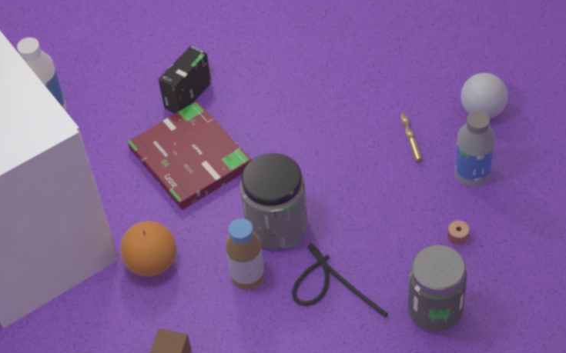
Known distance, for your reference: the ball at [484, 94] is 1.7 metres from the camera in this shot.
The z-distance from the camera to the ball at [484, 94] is 1.7 metres.
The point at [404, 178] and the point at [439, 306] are 0.26 metres apart.
